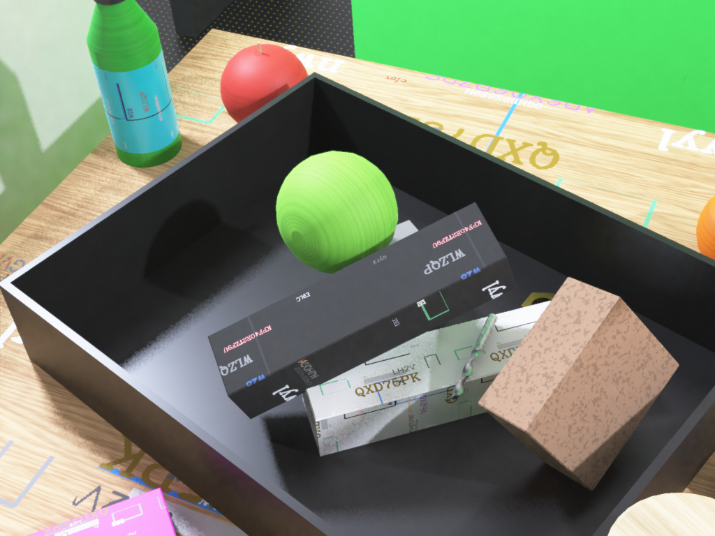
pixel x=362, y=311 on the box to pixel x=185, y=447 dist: 0.13 m
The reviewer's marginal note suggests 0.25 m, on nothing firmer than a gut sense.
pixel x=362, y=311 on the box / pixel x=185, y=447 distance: 0.13 m
